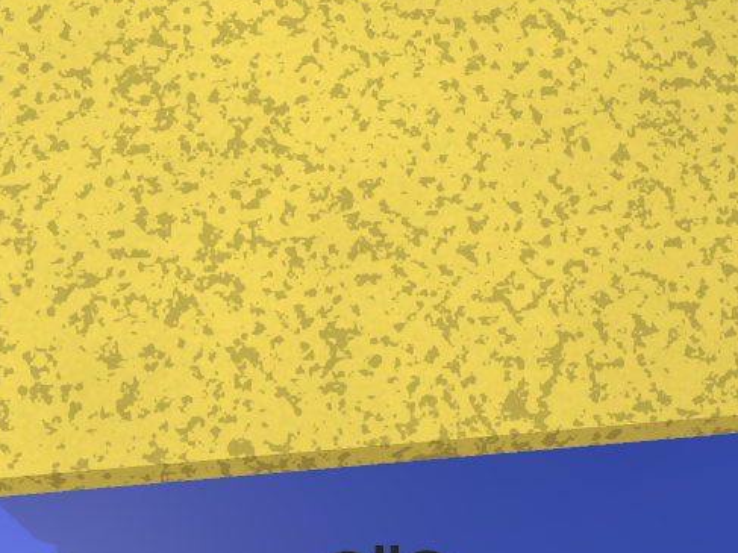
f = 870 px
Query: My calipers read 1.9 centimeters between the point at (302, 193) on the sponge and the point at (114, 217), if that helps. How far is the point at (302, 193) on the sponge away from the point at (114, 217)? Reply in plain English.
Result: According to the information above, 1.9 centimeters.
